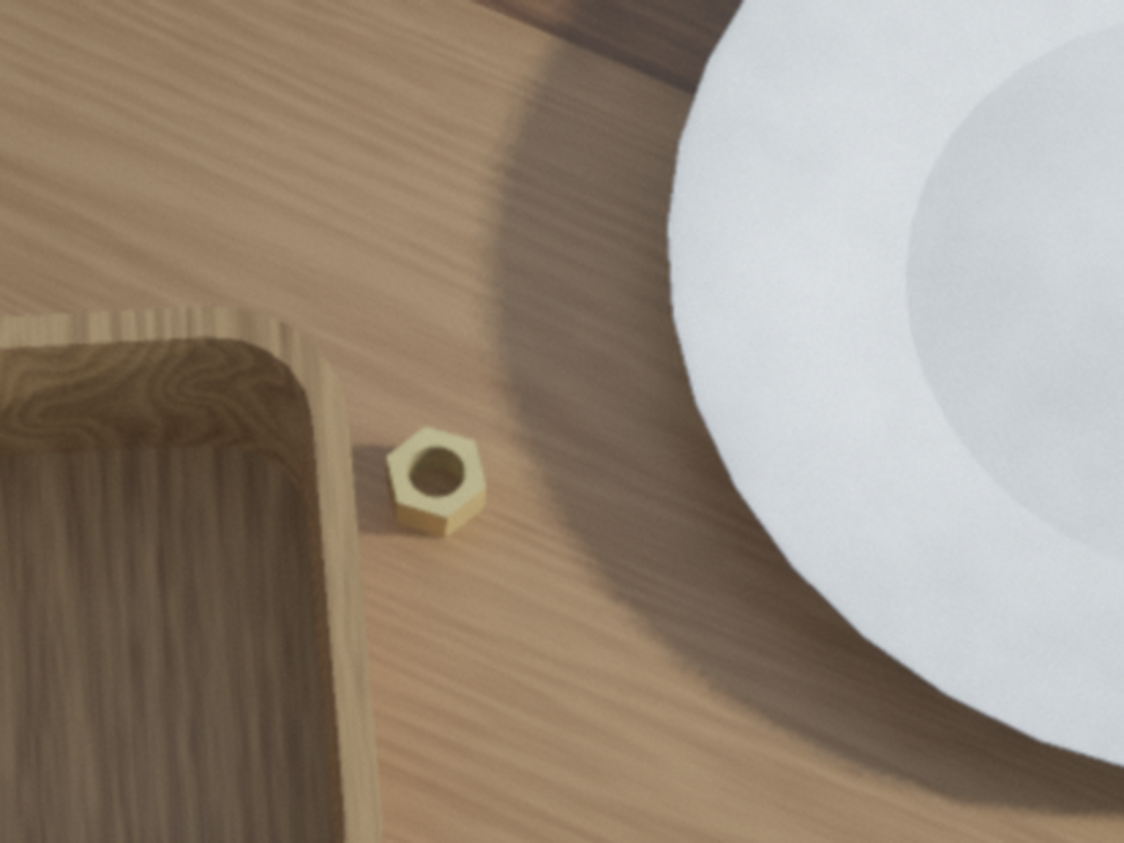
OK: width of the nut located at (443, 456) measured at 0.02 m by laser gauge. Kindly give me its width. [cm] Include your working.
Physical span = 2.0 cm, as given
So the width is 2.0 cm.
